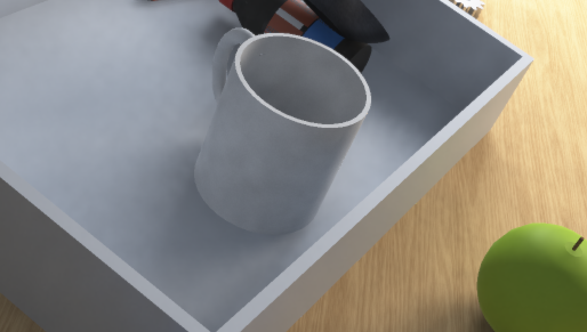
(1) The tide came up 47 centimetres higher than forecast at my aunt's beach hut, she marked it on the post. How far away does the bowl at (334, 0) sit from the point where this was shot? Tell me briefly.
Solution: Depth: 62.8 centimetres.
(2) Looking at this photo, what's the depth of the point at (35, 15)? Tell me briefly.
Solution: Close to 67.1 centimetres.
